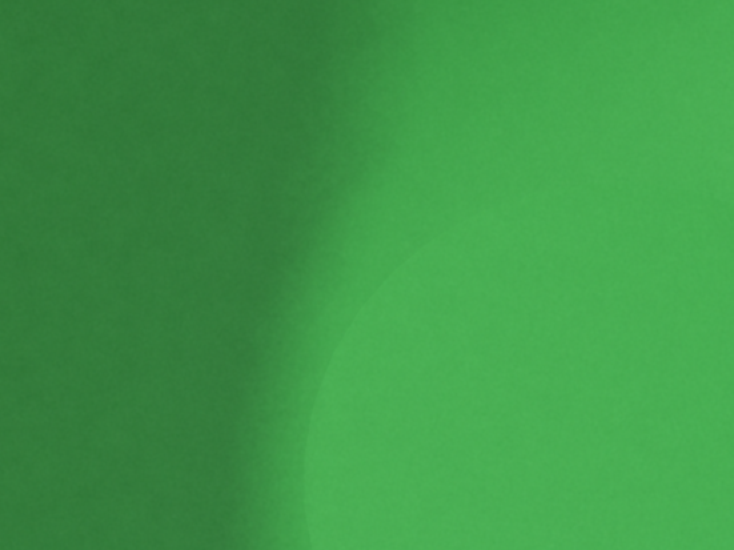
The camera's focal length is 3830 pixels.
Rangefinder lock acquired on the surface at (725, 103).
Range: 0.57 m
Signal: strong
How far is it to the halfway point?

Going by the figure you gave, it's 0.285 m.

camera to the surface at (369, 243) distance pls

In camera coordinates, the surface at (369, 243) has a depth of 0.565 m.

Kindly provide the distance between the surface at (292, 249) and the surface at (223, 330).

Going straight from the surface at (292, 249) to the surface at (223, 330) covers 0.016 m.

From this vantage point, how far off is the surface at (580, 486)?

The camera sees the surface at (580, 486) at a depth of 0.551 m.

